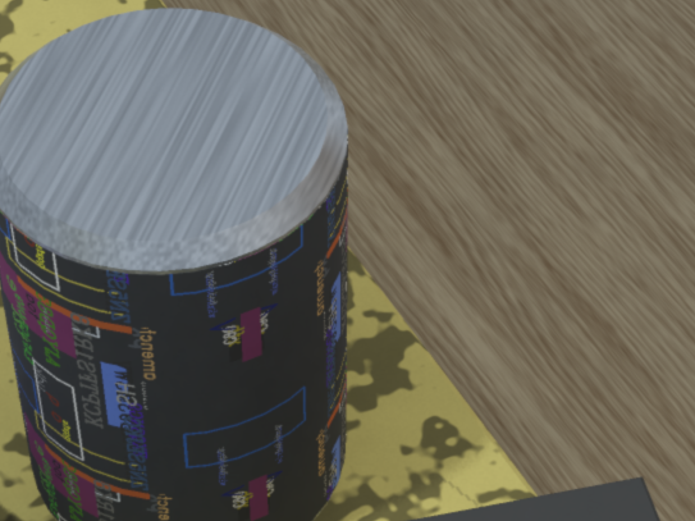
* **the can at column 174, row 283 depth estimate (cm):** 42.2
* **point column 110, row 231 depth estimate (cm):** 42.1
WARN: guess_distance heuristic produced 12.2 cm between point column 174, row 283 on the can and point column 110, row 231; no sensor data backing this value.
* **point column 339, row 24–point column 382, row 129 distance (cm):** 11
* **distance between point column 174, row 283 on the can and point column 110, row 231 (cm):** 1.6
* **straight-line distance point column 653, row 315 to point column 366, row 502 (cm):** 91.7
